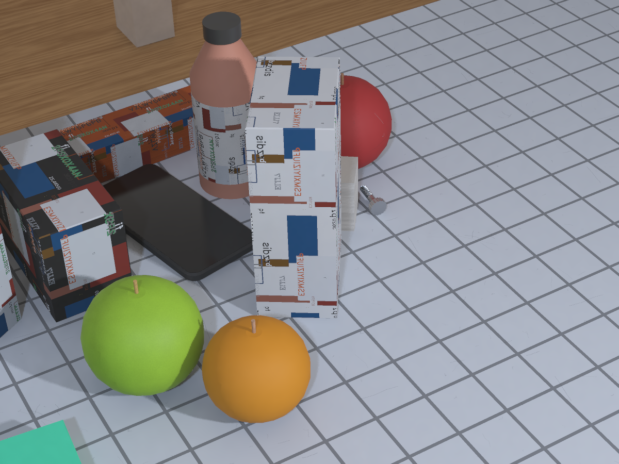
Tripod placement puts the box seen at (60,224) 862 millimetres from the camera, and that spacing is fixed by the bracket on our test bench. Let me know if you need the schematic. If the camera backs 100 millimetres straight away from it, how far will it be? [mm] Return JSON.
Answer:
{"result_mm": 962}
